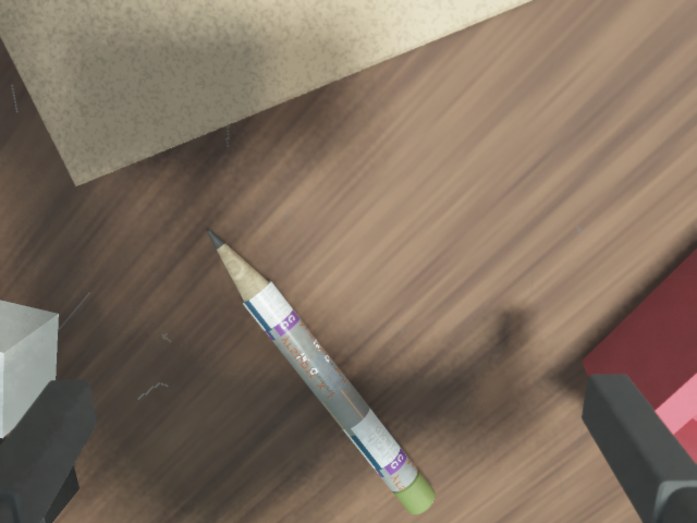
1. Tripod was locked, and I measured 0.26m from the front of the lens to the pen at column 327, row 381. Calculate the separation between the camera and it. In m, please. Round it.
0.26m.
